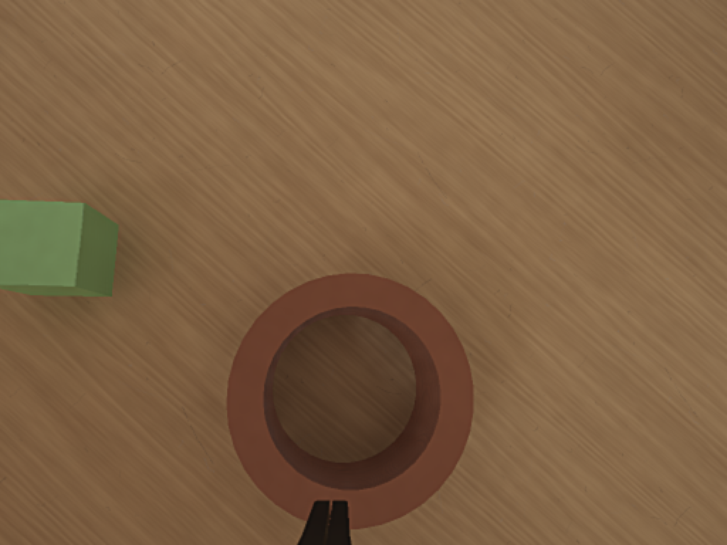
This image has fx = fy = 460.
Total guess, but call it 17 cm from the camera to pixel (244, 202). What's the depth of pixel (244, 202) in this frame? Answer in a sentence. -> It's roughly 25.4 cm from the lens.
